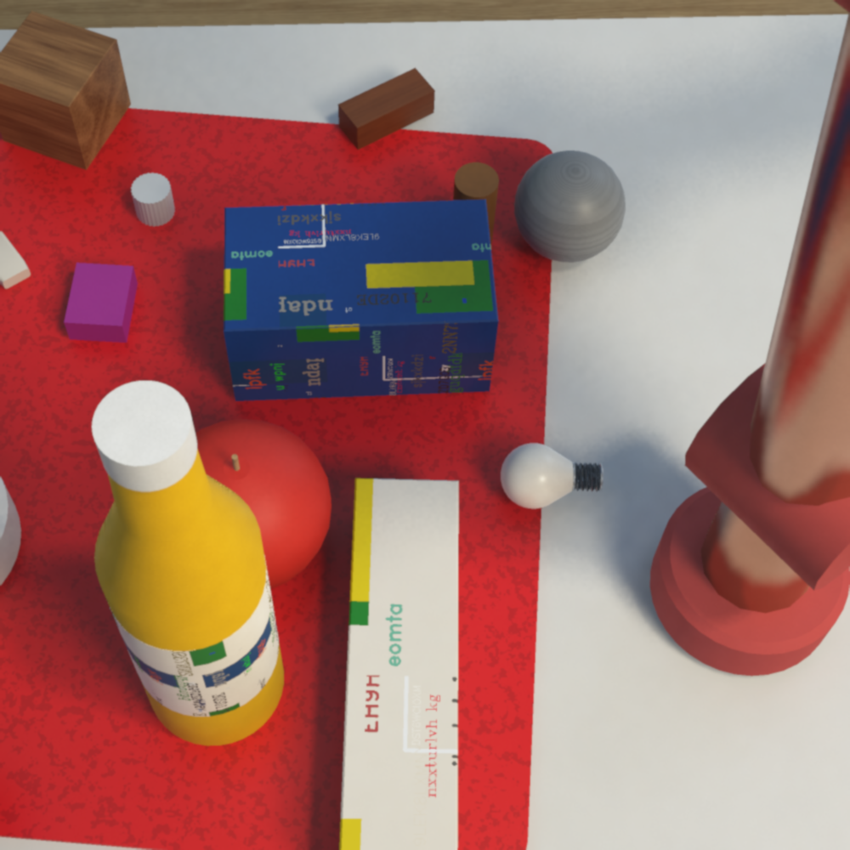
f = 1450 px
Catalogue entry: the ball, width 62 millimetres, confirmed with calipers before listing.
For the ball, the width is 62 millimetres.
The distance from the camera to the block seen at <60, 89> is 835 millimetres.
